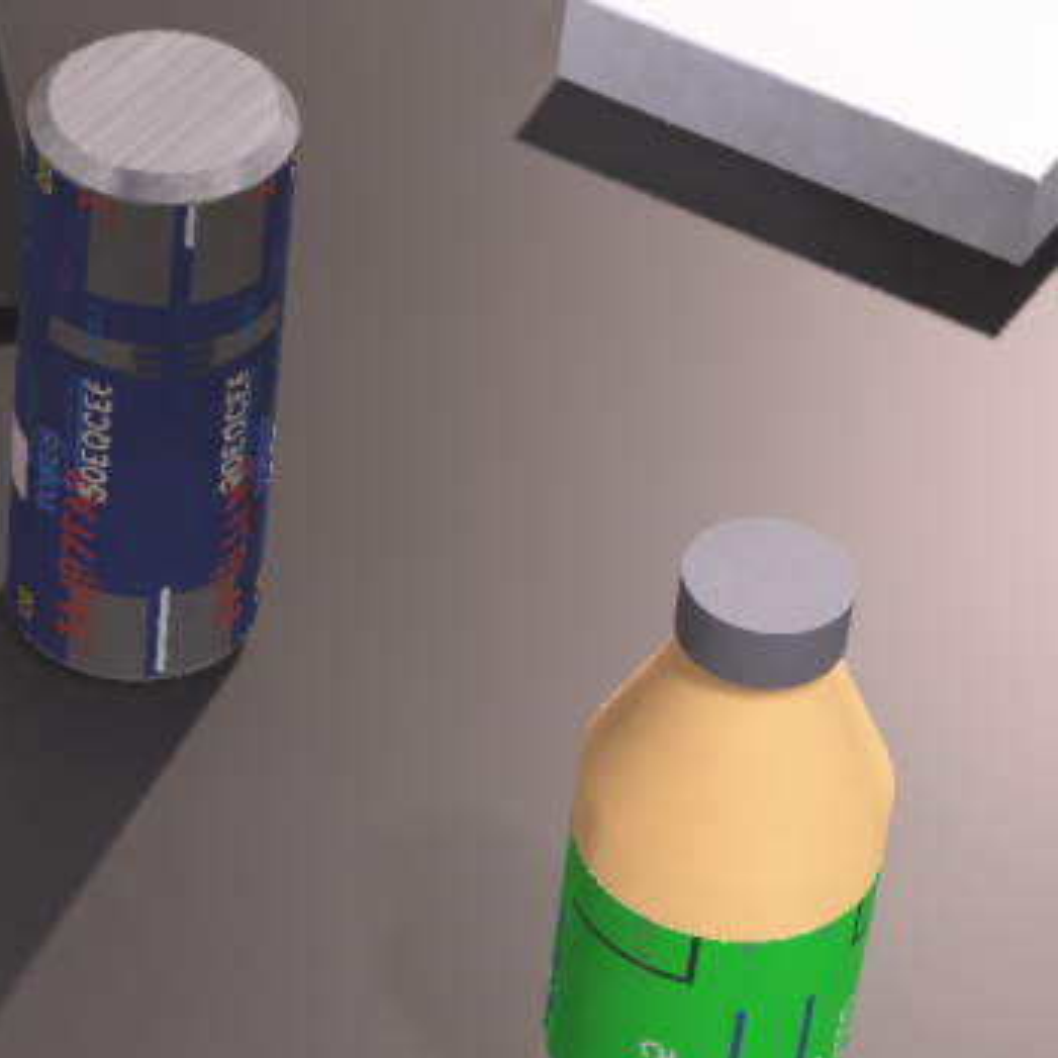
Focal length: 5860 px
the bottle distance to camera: 103 centimetres.
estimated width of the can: 5.1 centimetres.
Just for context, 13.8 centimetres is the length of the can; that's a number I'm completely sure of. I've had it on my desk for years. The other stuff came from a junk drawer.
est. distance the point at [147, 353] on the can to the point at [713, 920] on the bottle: 18.3 centimetres.
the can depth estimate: 114.5 centimetres.
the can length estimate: 13.8 centimetres.
